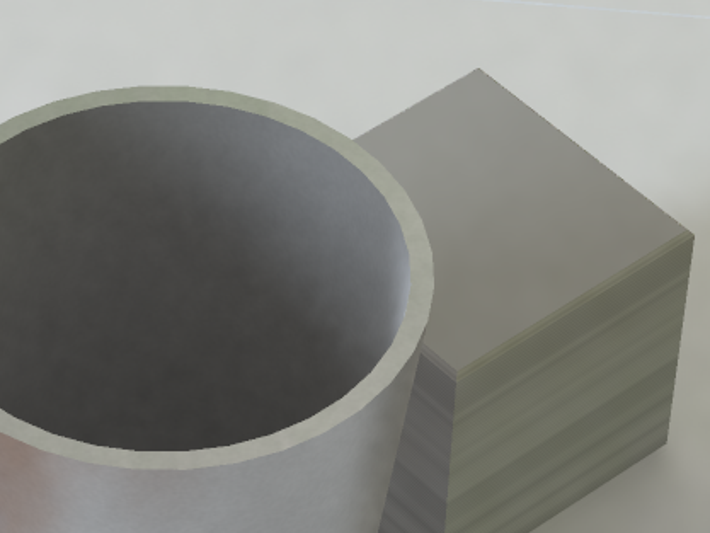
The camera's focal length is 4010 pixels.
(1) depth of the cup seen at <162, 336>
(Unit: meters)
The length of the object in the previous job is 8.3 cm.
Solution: 0.562
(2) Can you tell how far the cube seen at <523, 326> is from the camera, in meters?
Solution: 0.571
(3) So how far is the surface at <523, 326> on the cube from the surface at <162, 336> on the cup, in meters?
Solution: 0.052
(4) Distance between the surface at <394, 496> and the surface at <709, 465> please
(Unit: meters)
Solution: 0.054
